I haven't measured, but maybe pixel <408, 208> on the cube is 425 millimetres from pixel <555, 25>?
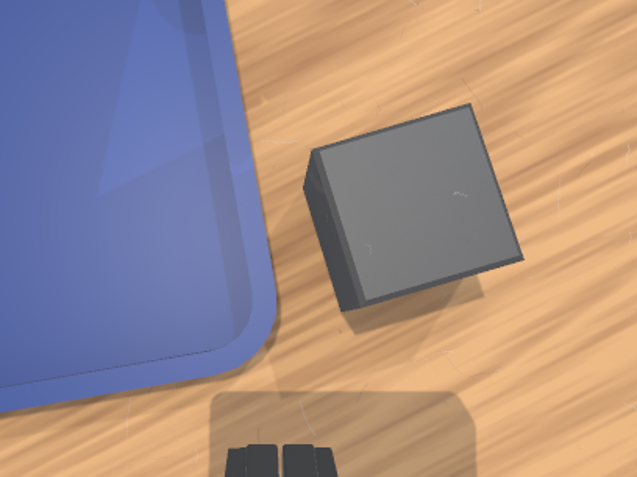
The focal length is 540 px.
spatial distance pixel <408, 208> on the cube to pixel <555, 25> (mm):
101
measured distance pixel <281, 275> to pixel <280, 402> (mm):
40
